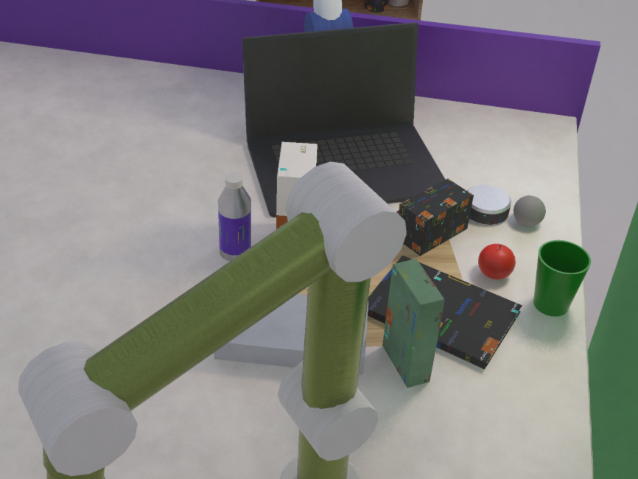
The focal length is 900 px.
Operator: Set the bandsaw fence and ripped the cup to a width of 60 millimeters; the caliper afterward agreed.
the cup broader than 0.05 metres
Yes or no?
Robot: yes
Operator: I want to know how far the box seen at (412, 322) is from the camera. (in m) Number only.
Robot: 1.08
